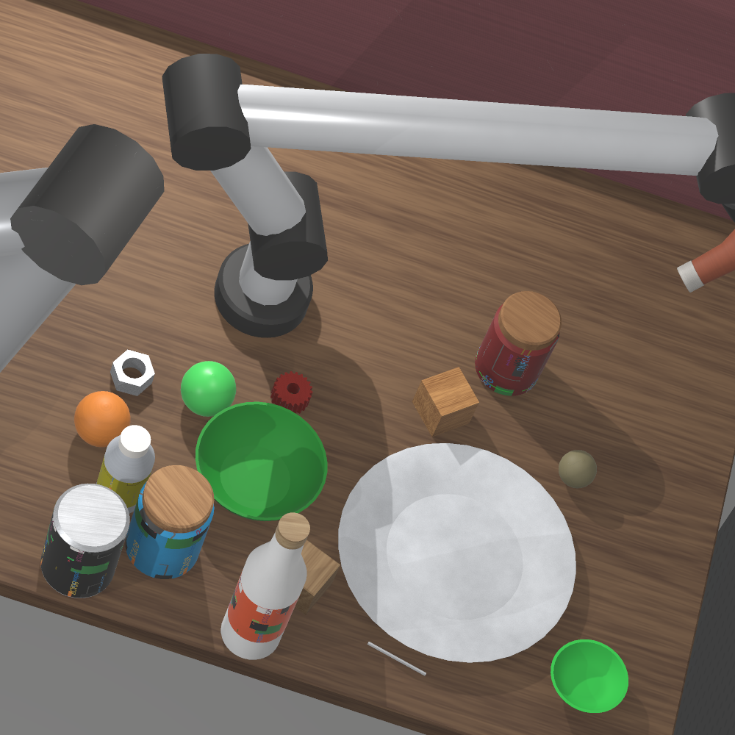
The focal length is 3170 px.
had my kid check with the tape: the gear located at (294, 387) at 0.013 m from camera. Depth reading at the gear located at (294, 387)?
It looks closer to 3.28 m, so I'd double-check that 0.013 m.
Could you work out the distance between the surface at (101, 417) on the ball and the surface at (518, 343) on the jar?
Around 0.44 m
